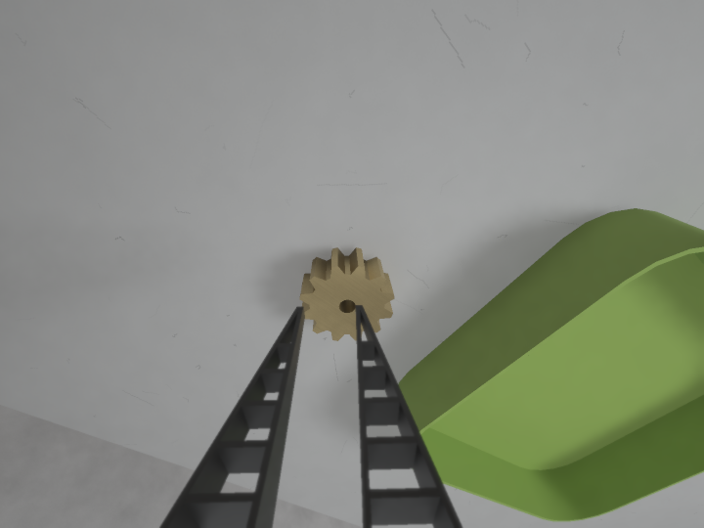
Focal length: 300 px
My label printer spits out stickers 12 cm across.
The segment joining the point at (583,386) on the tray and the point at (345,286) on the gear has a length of 24.1 cm.
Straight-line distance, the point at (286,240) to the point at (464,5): 14.1 cm.
